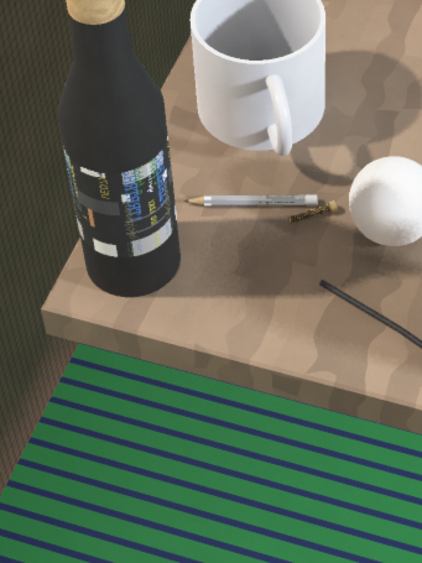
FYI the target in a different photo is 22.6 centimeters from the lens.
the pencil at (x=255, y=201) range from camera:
94.3 centimeters
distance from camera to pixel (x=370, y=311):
88.7 centimeters
